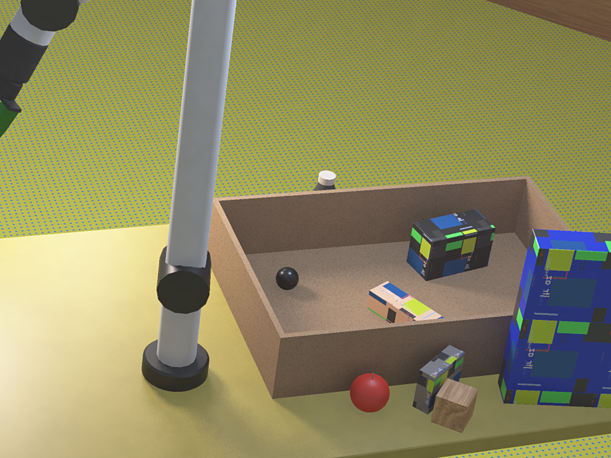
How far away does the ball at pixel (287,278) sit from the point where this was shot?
3 m
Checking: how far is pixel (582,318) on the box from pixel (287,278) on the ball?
0.53 m
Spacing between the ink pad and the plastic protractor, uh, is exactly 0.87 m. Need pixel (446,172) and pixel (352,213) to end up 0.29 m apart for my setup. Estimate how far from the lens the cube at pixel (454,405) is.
2.74 m
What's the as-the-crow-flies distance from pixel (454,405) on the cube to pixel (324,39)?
3.27 m
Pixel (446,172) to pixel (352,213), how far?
2.16 m
